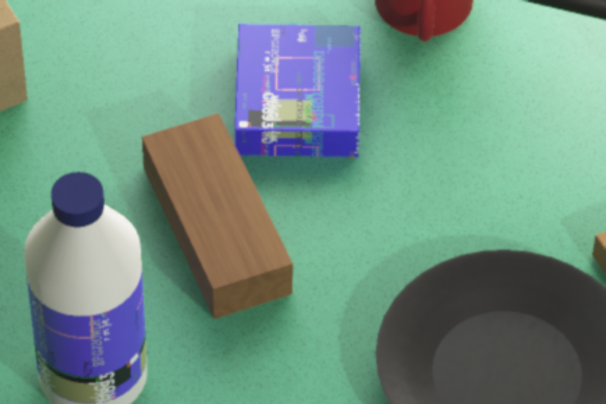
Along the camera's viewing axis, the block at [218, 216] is 177 cm out.
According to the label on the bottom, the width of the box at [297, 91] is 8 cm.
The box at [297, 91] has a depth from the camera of 184 cm.
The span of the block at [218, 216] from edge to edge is 6 cm.
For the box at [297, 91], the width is 8 cm.
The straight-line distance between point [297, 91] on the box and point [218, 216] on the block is 12 cm.
